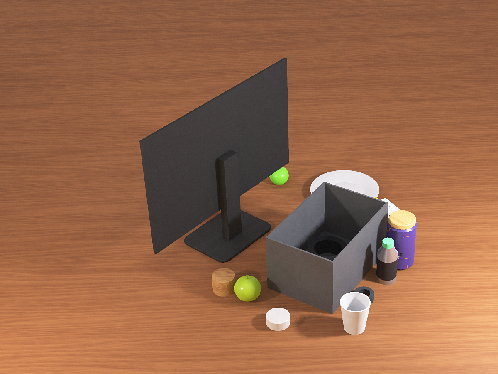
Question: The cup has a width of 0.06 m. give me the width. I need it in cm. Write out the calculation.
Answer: Real size = 6.0 cm (given)
There's nothing to calculate: the width is 6.0 cm.
